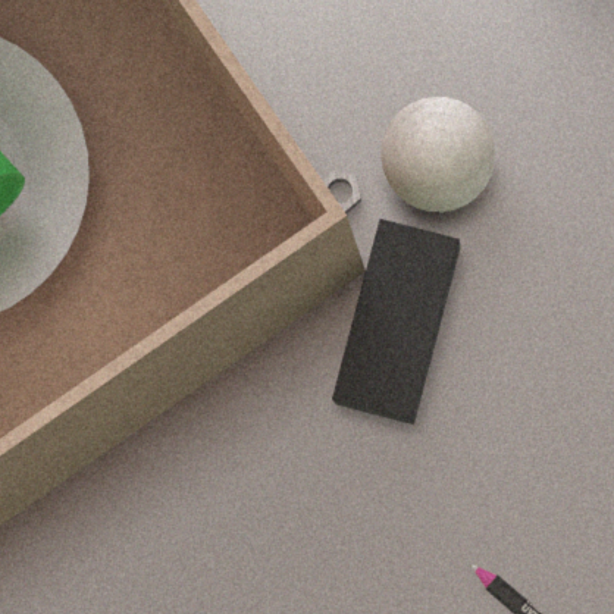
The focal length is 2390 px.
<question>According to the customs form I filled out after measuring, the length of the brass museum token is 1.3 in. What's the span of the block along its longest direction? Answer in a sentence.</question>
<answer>The longest visible dimension of the block is 3.7 in.</answer>
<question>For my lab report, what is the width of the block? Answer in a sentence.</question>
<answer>For the block, the width is 1.6 in.</answer>
